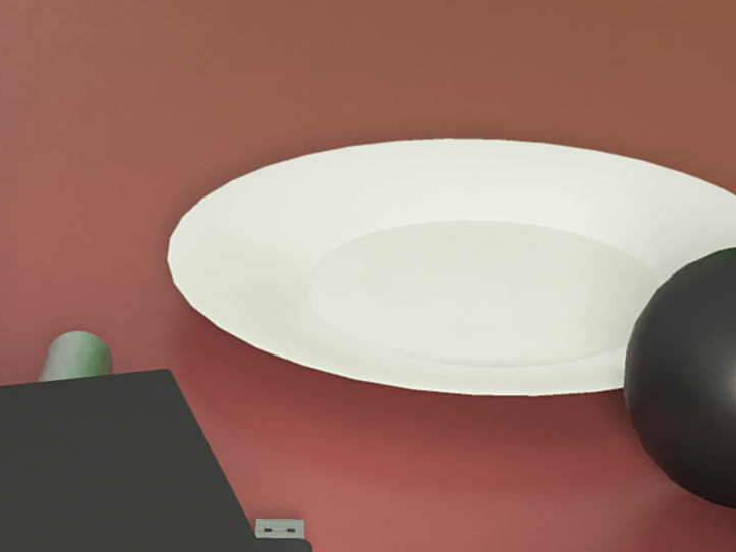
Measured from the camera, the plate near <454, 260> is 32.9 inches away.
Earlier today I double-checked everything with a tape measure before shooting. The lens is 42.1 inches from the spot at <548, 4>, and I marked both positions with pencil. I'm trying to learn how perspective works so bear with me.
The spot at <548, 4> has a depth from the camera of 42.1 inches.
